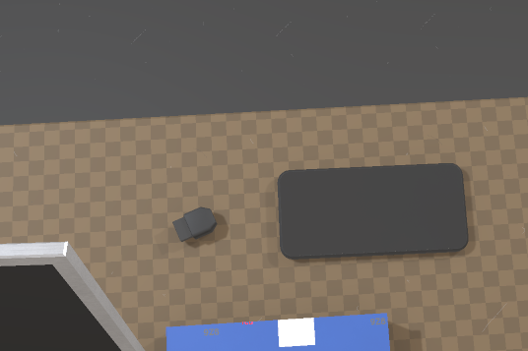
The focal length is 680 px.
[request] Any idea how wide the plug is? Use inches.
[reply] 0.8 in
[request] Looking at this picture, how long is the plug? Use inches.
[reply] 1.2 in
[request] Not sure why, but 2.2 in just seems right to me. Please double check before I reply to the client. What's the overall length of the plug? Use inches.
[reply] 1.2 in
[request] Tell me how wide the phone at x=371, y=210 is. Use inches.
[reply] 2.7 in
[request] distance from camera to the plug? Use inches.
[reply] 20.3 in
